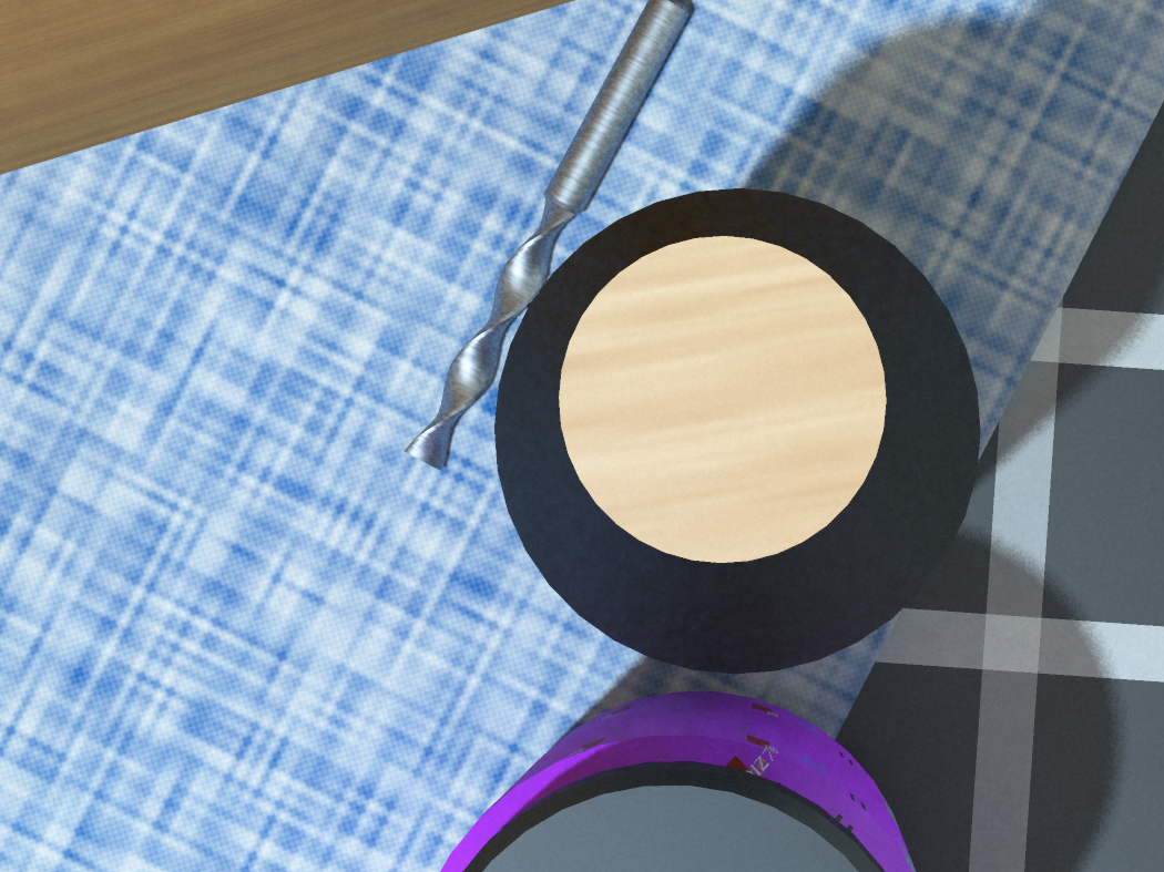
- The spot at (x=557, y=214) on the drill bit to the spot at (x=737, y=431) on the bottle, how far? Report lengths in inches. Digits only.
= 9.1
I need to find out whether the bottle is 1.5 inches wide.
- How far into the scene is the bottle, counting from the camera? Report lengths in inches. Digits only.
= 10.6
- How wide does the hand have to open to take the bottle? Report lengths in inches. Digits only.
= 2.3
